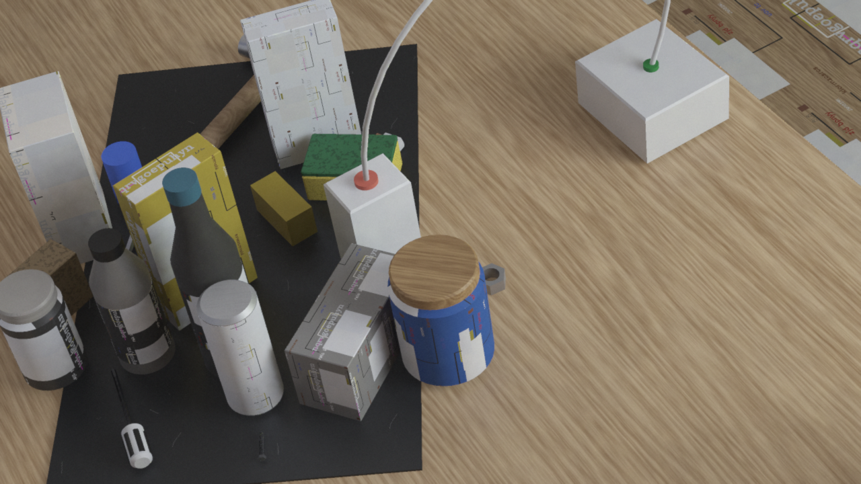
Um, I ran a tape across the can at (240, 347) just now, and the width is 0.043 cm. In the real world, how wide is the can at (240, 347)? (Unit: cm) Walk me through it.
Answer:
0.043 cm can't be right, so I'll go by the picture.
Depth ≈ 147.2 cm
Endpoints: (213, 357), (269, 338)
Apparent size = sqrt((269 - 213)^2 + (357 - 338)^2) = 59 px
Focal length ≈ 1680 px
Real size = depth * apparent size / focal length = 147.2 * 59 / 1680 = 5.2 cm
